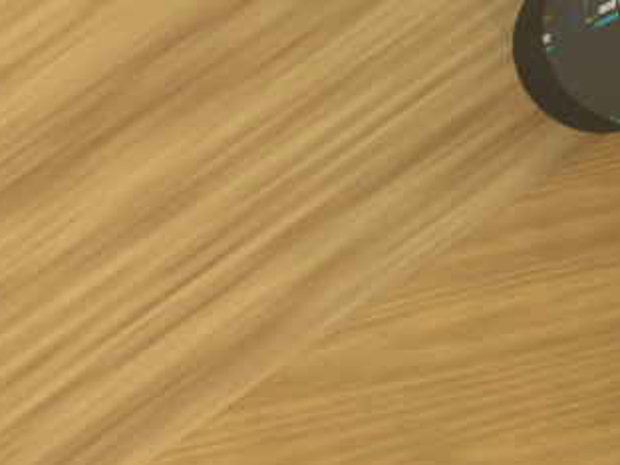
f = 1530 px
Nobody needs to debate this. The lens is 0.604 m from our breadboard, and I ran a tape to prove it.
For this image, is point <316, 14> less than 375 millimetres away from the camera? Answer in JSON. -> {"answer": false}
